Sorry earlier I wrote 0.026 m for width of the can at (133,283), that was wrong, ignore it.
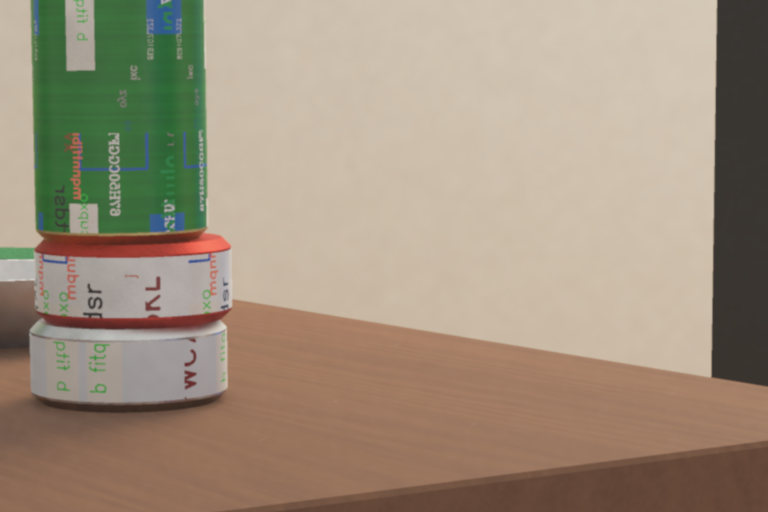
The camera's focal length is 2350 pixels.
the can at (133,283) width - 0.035 m.
